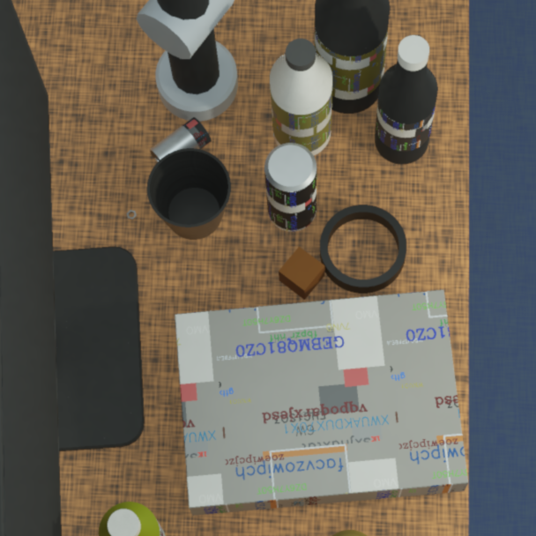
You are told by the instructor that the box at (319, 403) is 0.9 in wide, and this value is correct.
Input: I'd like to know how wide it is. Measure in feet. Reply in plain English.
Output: I think there's been a mix-up: it looks like 0.9 feet, not 0.9 in.
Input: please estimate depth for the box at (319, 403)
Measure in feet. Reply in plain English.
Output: Roughly 5.5 feet.
